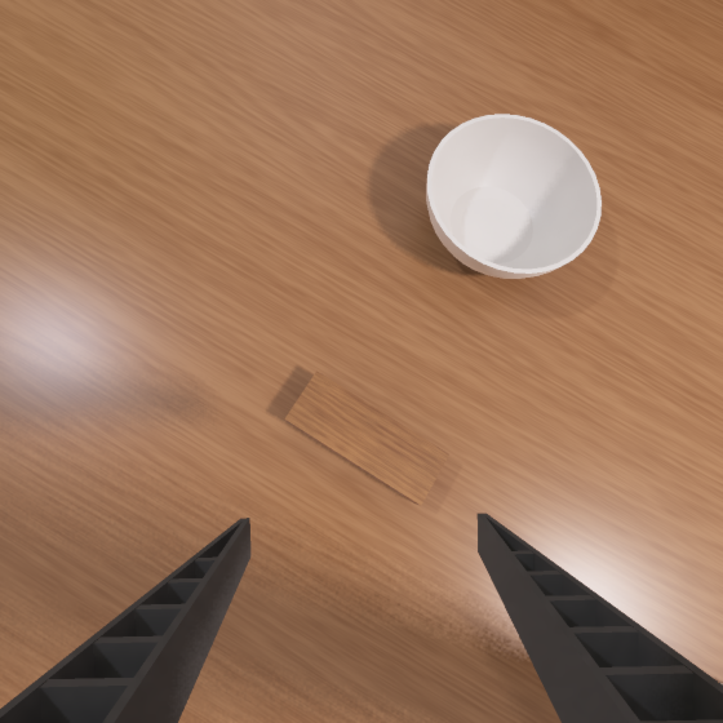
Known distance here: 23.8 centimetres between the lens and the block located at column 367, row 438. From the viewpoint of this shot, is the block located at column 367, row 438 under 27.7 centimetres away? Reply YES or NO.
YES
